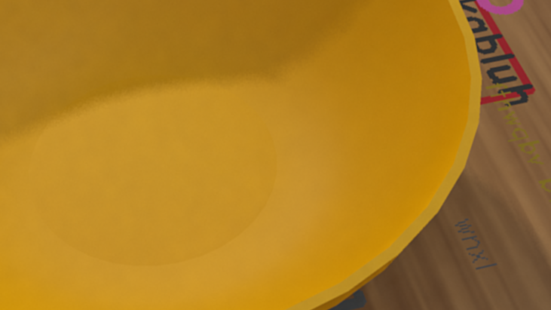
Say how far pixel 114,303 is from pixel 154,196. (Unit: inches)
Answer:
1.6 inches.
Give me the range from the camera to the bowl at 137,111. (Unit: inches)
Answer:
14.4 inches.
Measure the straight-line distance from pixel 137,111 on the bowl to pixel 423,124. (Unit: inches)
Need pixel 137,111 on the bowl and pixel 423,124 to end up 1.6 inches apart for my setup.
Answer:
3.8 inches.
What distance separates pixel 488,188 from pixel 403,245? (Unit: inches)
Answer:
3.4 inches.
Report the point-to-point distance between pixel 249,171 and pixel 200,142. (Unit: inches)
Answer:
0.8 inches.
